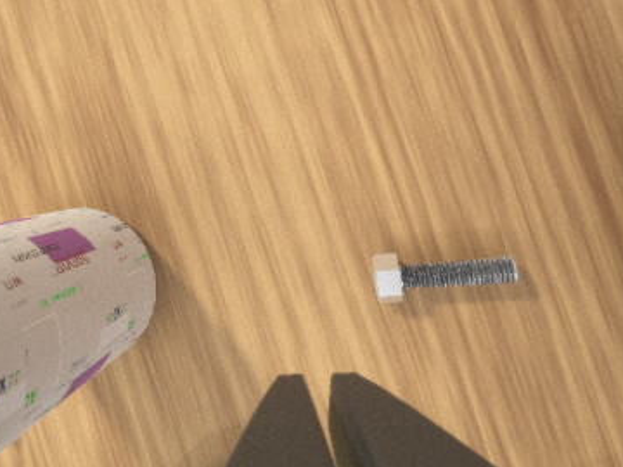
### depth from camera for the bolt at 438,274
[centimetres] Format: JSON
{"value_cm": 19.7}

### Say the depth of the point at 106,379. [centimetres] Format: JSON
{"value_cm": 22.9}

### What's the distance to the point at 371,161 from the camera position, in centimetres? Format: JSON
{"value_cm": 20.4}

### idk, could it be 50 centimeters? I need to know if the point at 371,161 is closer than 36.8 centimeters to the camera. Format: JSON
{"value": true}

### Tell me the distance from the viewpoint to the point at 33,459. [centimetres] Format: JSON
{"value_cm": 23.9}

